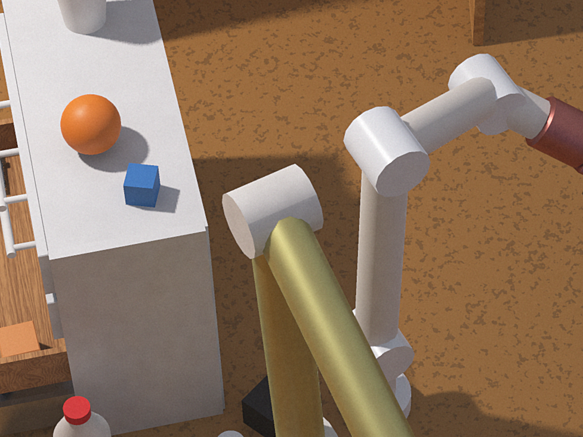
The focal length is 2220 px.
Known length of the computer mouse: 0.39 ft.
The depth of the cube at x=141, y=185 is 8 ft.
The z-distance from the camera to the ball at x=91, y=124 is 8 ft.
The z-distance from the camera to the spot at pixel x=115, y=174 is 8 ft.
